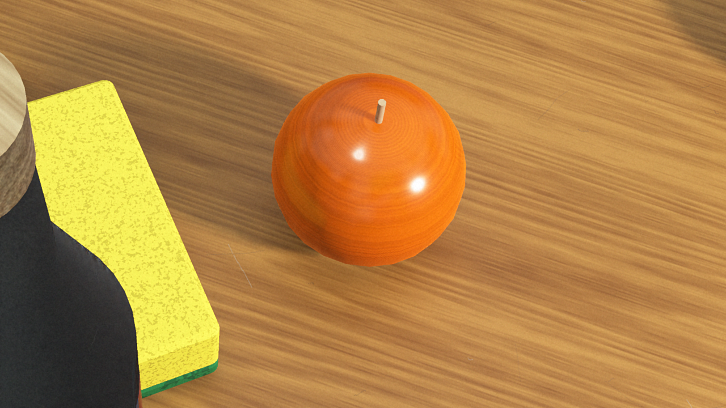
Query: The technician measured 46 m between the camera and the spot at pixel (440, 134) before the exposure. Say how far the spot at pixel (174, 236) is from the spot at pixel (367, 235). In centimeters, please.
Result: 6.1 cm
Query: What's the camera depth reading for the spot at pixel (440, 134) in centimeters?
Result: Roughly 45.9 cm. The 46 m figure must have the wrong number or unit.
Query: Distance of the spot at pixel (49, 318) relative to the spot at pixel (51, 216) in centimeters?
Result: 17.7 cm
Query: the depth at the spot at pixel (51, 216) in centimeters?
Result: 45.6 cm
